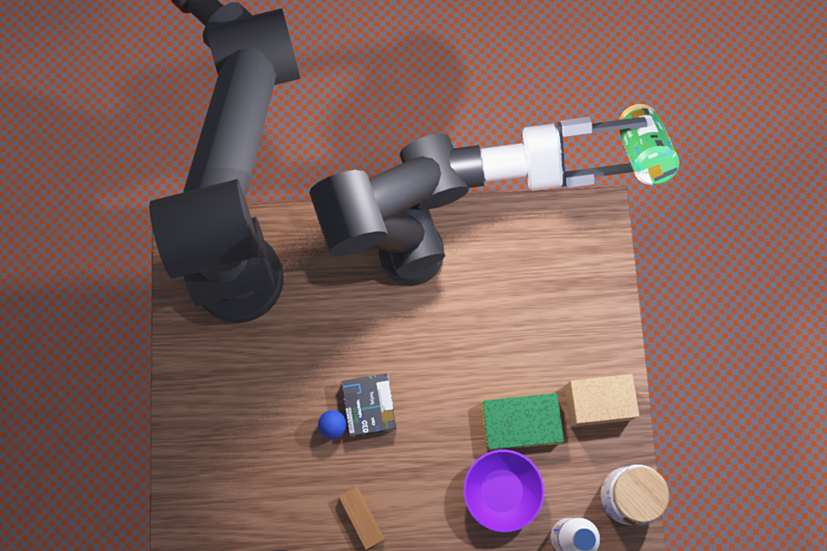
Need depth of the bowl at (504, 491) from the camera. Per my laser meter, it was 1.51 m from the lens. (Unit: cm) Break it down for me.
Depth = 151.0 cm (your figure)
There's nothing to calculate: the depth is 151.0 cm.
